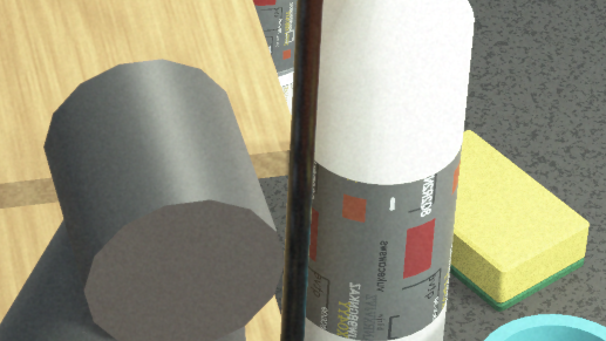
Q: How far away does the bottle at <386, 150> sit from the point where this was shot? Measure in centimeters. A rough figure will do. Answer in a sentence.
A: Its depth is about 157 centimeters.
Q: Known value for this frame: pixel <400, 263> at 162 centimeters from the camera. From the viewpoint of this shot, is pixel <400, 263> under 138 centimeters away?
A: Nope.
